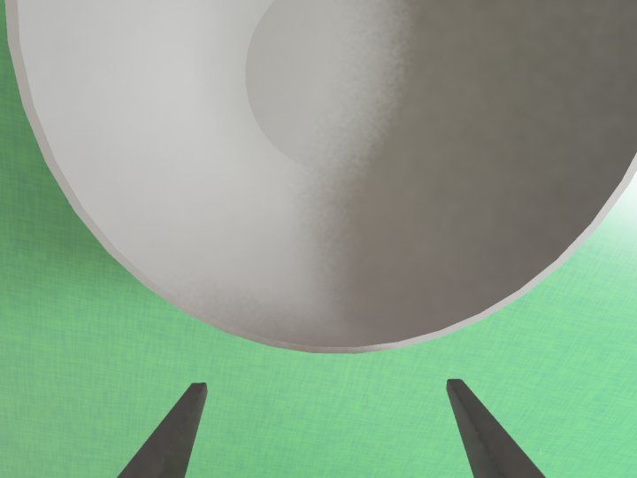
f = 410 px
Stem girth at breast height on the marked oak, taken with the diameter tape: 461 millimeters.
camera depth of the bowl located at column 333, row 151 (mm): 175
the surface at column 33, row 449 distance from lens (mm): 244
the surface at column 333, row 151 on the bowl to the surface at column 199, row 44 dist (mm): 66
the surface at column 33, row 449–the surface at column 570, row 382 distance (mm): 320
